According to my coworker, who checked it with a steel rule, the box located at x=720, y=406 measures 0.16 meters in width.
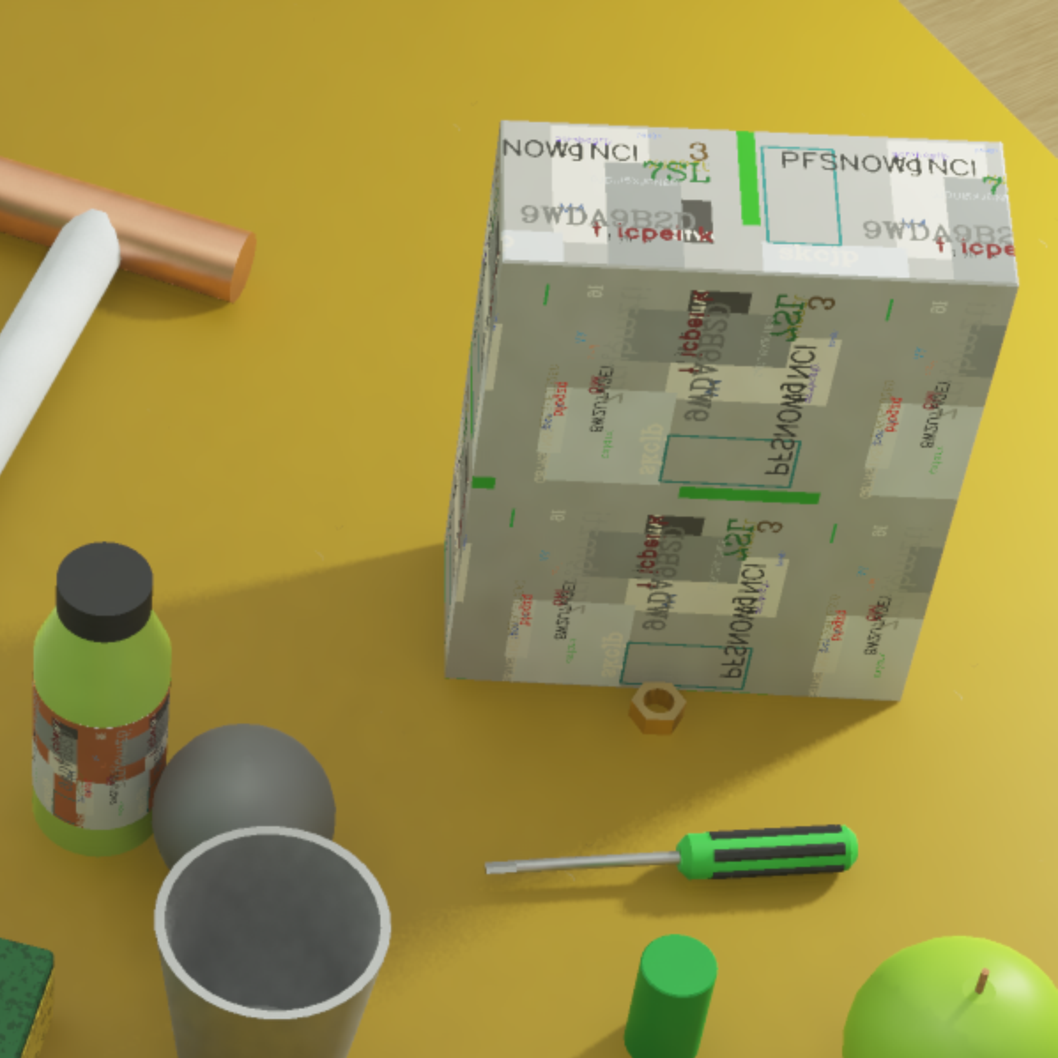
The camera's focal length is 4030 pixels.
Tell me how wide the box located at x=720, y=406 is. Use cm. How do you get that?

Actual span ~ 16.0 cm, as given
No estimate is needed, so the answer is 16.0 cm.
